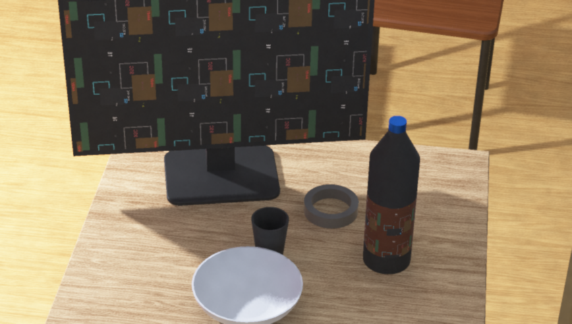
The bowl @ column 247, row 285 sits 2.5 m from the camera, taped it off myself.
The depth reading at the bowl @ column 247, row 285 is 2.5 m.
